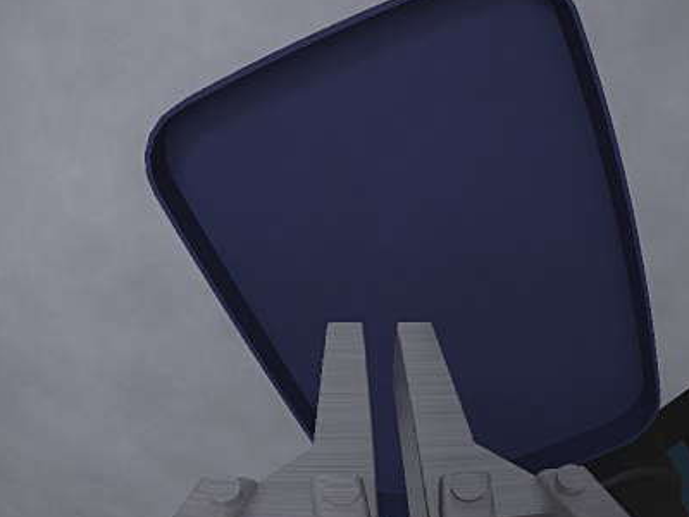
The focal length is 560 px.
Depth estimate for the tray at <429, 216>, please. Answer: Approx. 233 mm.
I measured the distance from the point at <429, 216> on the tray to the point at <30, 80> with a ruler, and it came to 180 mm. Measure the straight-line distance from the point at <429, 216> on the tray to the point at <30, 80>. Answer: 180 mm.
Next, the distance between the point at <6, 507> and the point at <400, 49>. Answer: Approx. 401 mm.
